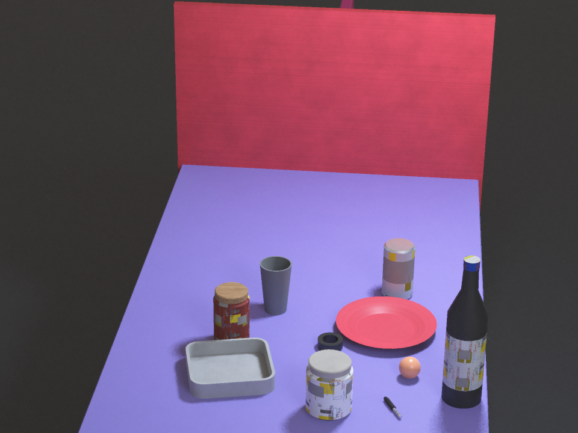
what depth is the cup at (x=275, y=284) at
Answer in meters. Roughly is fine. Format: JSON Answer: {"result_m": 3}
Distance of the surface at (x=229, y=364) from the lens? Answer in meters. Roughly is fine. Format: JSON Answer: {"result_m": 2.9}
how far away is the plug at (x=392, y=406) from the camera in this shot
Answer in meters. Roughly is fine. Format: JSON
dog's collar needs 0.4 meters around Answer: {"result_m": 2.7}
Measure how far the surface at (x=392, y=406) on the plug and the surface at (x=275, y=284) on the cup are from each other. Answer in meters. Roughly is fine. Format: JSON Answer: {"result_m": 0.4}
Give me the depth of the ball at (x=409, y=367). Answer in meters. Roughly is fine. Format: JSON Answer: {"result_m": 2.8}
